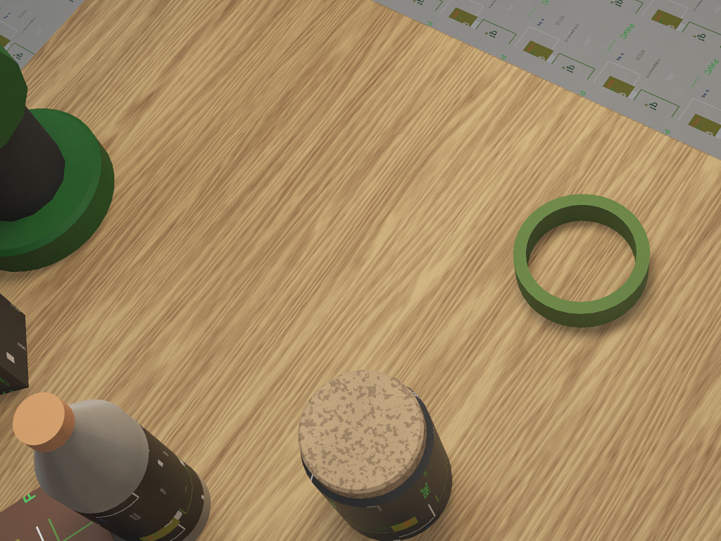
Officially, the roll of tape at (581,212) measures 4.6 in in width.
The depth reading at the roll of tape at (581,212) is 39.5 in.
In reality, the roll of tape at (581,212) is 4.6 in wide.
